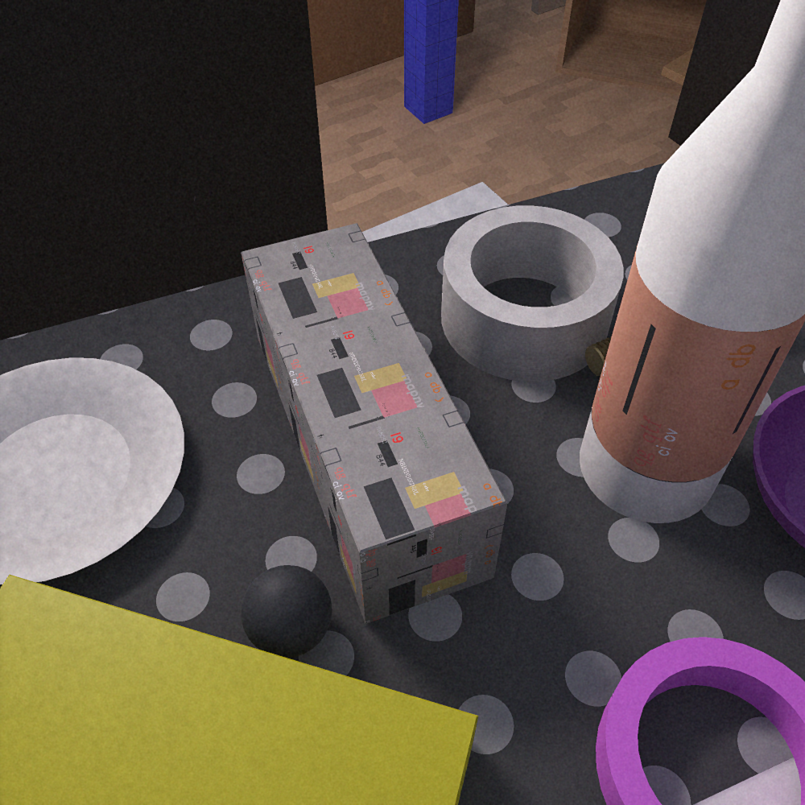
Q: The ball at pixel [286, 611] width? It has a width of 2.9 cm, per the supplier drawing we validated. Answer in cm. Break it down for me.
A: Actual size ≈ 2.9 cm (as stated)
There's nothing to calculate: the width is 2.9 cm.
